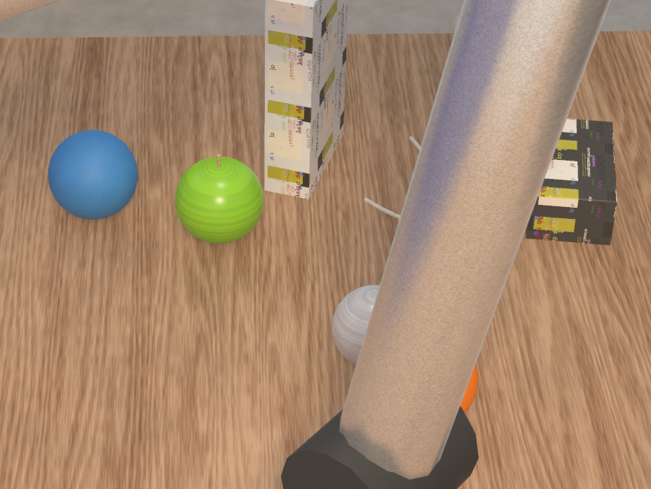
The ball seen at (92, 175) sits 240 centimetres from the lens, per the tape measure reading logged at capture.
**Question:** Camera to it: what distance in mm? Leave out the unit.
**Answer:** 2400

